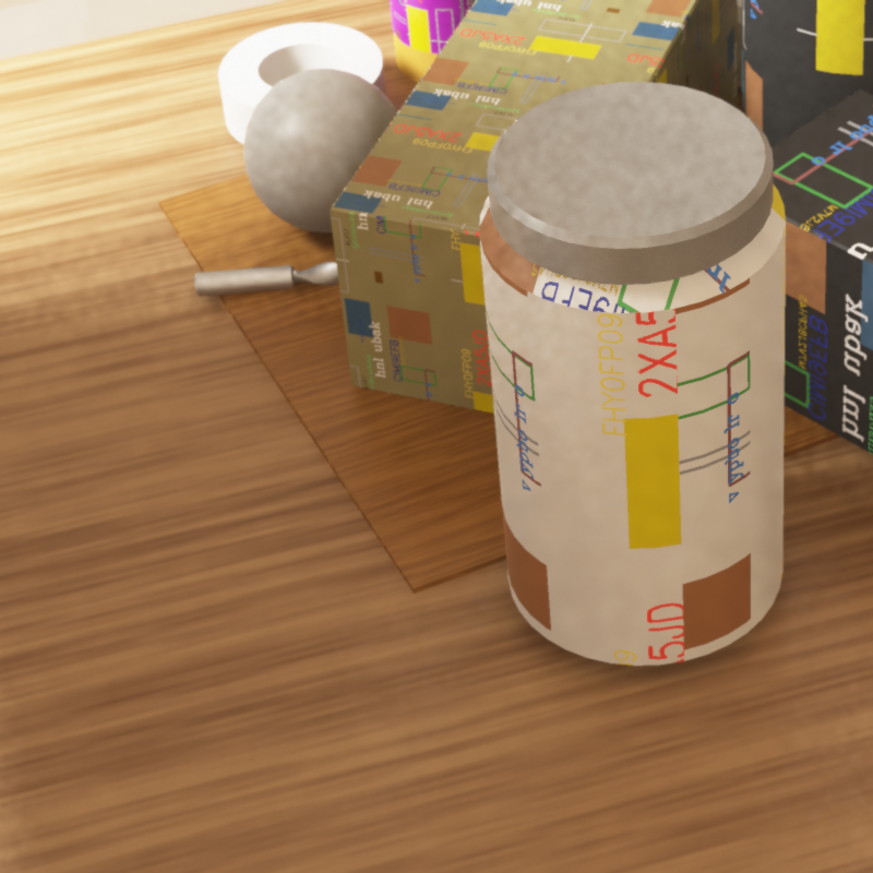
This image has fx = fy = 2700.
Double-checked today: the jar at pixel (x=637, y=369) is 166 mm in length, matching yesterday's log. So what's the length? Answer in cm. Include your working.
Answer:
Actual size = 16.6 cm (your figure)
Answer: 16.6 cm
